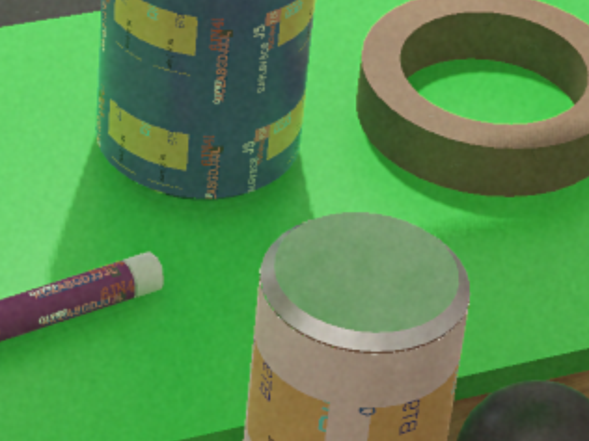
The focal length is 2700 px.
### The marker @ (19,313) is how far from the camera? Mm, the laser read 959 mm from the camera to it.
The distance from the camera to the marker @ (19,313) is 959 mm.

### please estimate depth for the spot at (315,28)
Measured from the camera, the spot at (315,28) is 1131 mm away.

